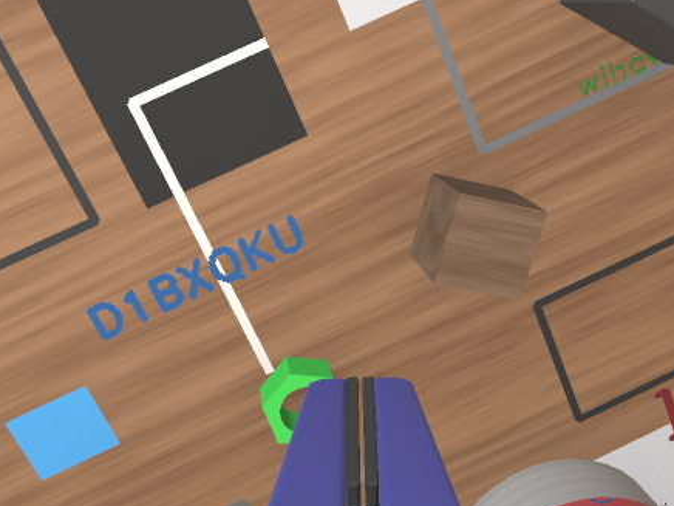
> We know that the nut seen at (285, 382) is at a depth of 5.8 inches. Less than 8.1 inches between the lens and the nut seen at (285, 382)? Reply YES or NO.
YES
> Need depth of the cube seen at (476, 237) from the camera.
It's 5.3 inches away.
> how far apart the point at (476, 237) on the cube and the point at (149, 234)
Straight line: 2.4 inches.
